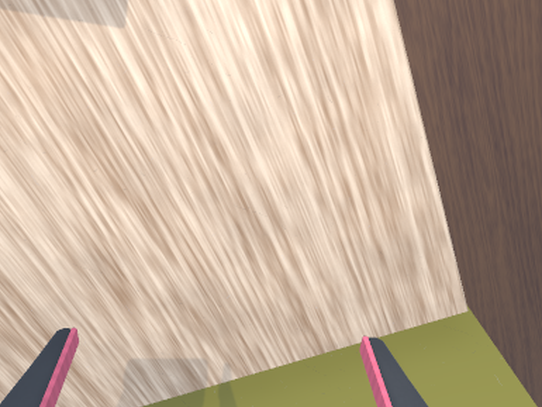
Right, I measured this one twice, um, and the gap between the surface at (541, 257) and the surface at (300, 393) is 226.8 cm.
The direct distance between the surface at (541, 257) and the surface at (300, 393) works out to 226.8 cm.
